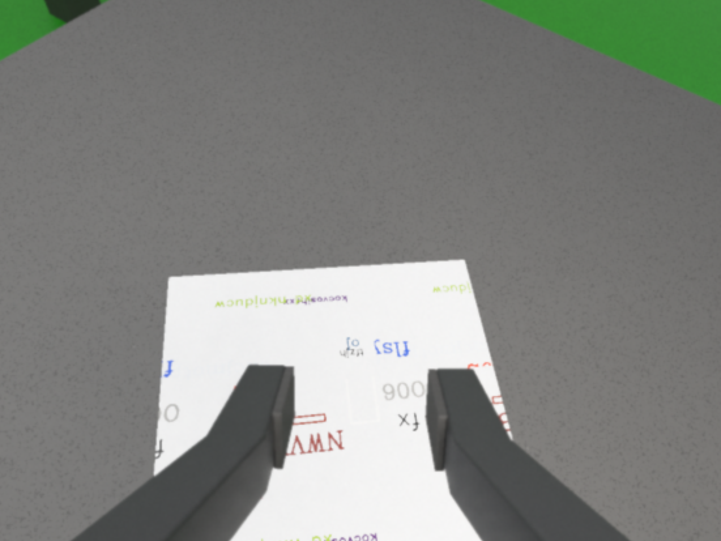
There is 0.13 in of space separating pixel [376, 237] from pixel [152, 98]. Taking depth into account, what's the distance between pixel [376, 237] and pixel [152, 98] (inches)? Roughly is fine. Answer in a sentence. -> That 0.13 in doesn't fit this picture. I'd estimate 9 in.
